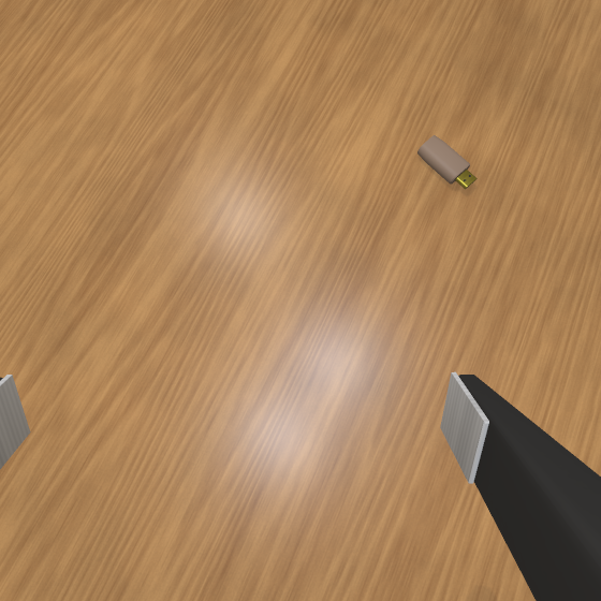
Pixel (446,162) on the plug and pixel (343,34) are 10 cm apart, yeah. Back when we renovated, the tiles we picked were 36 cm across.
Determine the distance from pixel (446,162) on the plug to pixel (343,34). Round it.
10 cm.
